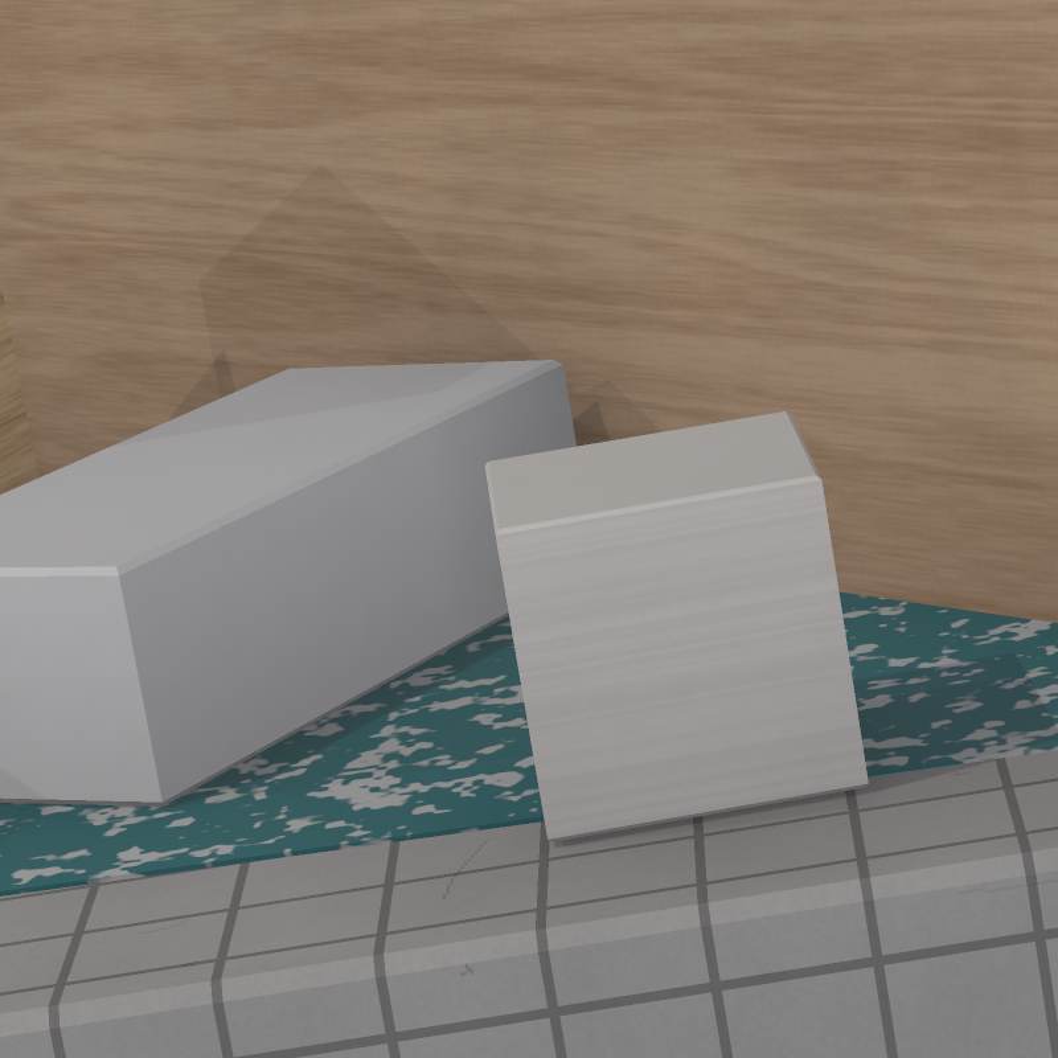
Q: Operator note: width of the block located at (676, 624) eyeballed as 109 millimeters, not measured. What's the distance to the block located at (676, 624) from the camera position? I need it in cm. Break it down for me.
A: Actual size ~ 3.8 cm
Edges: (516, 652), (838, 597)
Size in the image = sqrt((838 - 516)**2 + (652 - 597)**2) = 327 px
Focal length ~ 4710 px
Distance = focal length * actual size / size in the image = 4710 * 3.8 / 327 = 54.7 cm
